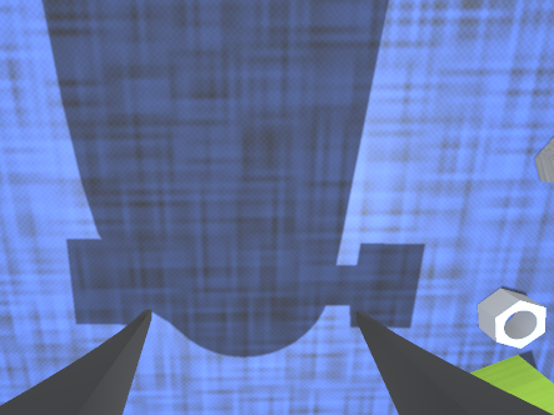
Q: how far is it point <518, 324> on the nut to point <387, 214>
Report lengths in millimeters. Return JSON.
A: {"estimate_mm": 75}
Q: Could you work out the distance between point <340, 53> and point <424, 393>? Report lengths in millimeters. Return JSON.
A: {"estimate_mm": 106}
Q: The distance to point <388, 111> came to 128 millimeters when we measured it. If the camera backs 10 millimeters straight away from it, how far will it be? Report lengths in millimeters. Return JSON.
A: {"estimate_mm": 138}
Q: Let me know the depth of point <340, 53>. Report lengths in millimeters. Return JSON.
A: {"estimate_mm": 121}
